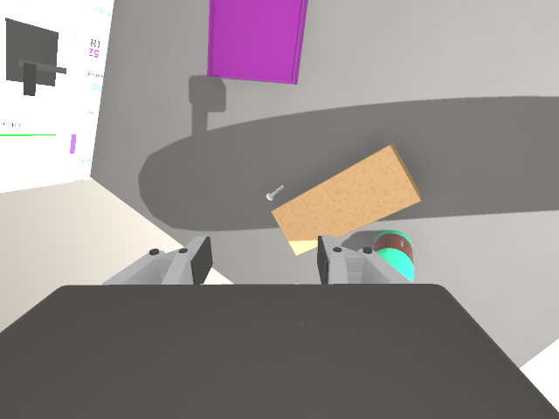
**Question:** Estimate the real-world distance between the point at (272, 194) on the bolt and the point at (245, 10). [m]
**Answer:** 0.257m

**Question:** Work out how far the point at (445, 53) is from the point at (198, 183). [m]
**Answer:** 0.398m

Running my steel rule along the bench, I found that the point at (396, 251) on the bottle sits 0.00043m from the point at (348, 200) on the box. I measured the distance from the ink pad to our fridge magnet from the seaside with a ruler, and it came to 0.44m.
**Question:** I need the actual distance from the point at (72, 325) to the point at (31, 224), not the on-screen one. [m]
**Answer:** 2.794m

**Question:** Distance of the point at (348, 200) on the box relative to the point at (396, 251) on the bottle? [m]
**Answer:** Roughly 0.078m. The 0.00043m figure must have the wrong number or unit.

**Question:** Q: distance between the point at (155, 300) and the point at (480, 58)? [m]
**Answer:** 0.38m

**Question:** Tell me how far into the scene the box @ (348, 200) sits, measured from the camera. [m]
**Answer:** 0.327m

